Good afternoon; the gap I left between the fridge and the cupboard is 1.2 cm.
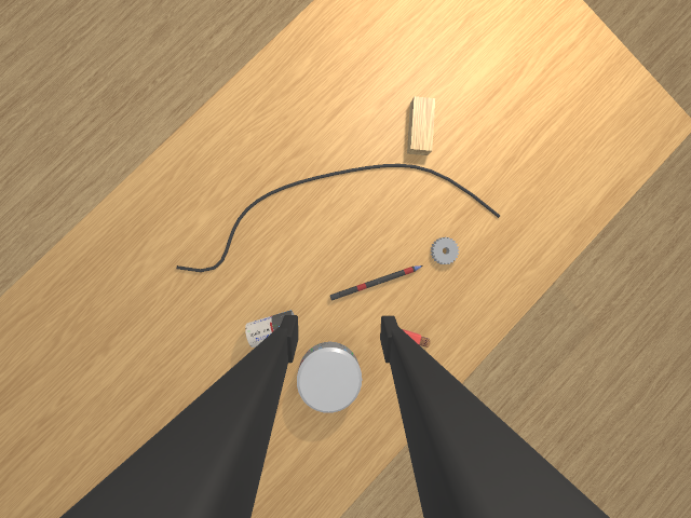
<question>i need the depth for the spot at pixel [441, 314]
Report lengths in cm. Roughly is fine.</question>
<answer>42</answer>
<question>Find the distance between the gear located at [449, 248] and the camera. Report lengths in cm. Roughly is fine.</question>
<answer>41</answer>
